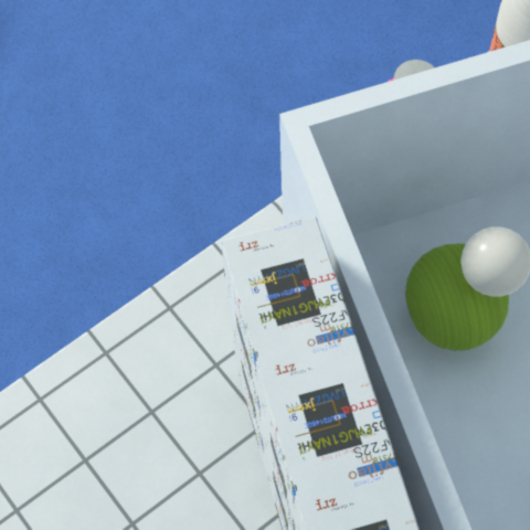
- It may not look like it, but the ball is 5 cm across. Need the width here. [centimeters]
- 5 cm
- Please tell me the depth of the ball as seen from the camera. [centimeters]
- 91.6 cm
